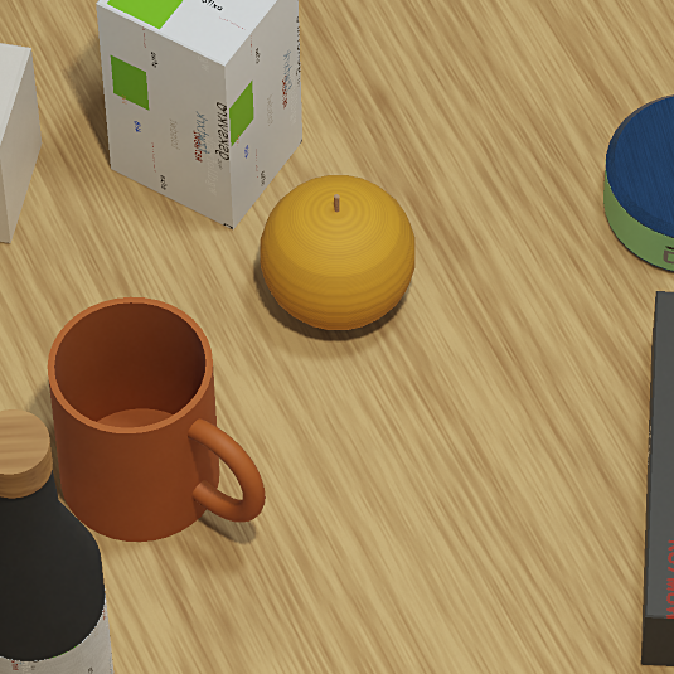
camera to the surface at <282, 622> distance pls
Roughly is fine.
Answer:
1.9 m.
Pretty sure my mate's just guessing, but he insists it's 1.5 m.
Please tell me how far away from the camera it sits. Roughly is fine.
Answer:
1.9 m.
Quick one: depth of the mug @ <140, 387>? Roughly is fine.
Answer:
2 m.
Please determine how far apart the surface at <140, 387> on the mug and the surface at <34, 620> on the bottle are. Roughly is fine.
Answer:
0.2 m.
